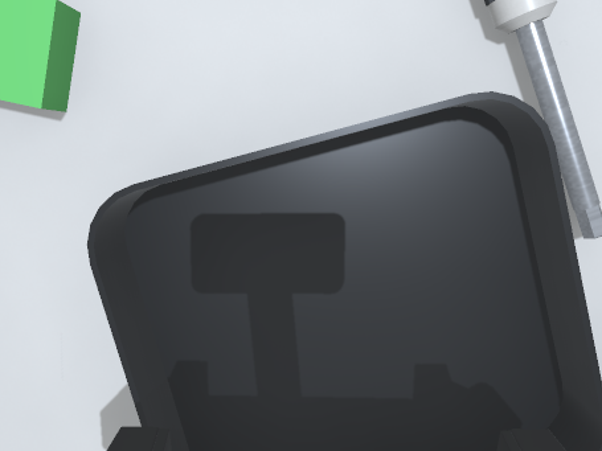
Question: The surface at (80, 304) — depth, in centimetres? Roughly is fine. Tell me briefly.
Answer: 20 cm, roughly.

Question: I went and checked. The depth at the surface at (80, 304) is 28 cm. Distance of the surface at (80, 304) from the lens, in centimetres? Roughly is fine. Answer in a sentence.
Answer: That's 28 cm.

